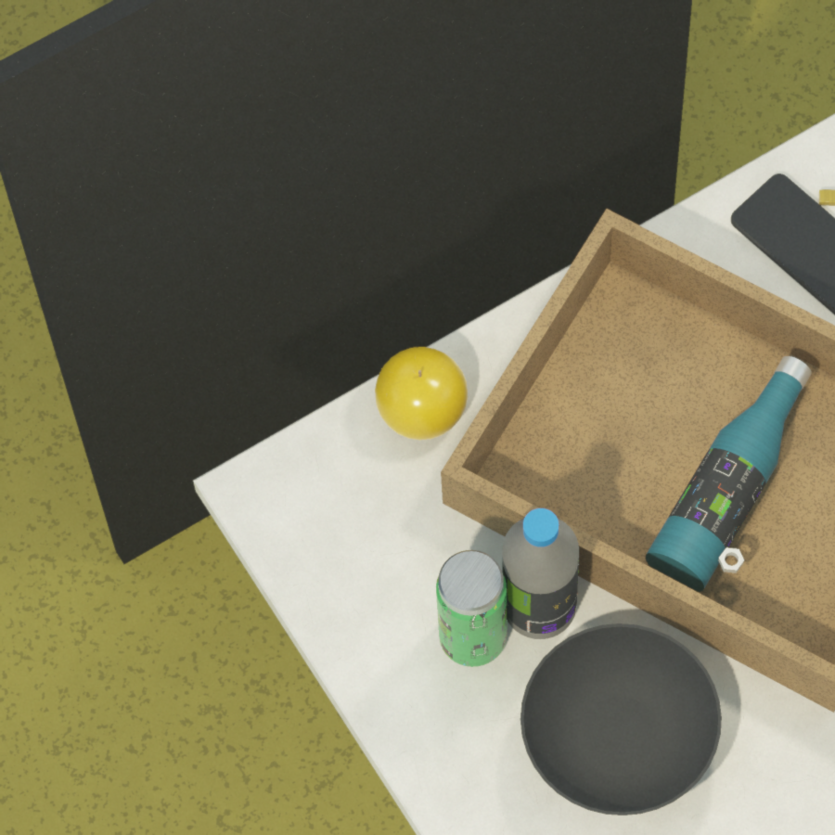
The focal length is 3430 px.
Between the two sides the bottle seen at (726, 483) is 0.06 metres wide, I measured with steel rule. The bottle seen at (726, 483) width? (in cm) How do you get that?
True size = 6.0 cm, as given
Answer: 6.0 cm
